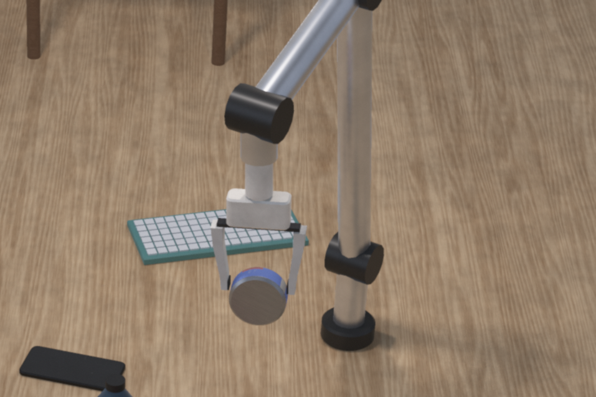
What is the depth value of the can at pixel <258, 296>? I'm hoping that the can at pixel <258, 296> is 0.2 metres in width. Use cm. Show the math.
Actual size: about 8.4 cm
Edge pixels: (231, 287), (285, 305)
Size in pixels = sqrt((285 - 231)^2 + (305 - 287)^2) = 57 px
Focal length: about 2020 px
Distance from the camera = focal length * actual size / size in pixels = 2020 * 8.4 / 57 = 297.7 cm
